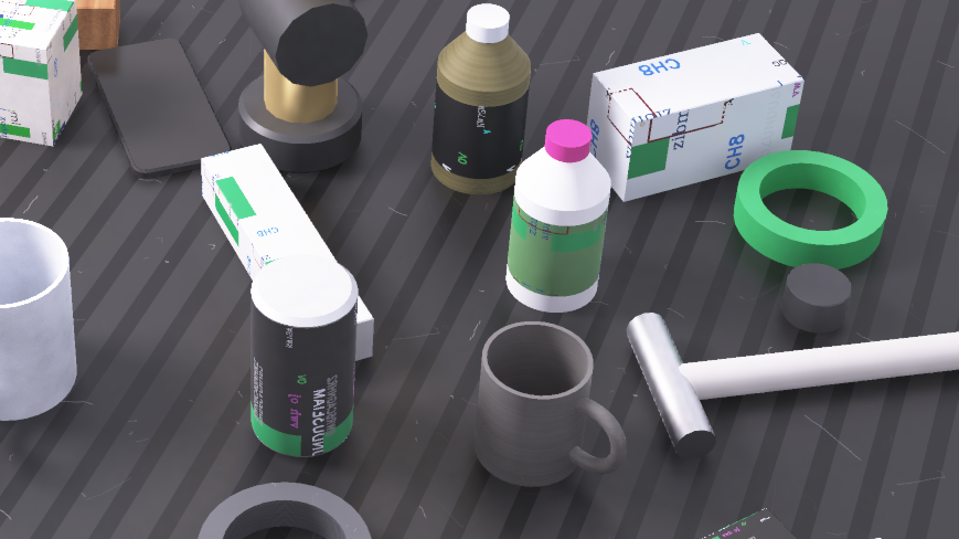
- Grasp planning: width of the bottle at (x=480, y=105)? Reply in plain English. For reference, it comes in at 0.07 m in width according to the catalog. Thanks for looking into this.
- For the bottle at (x=480, y=105), the width is 0.07 m.
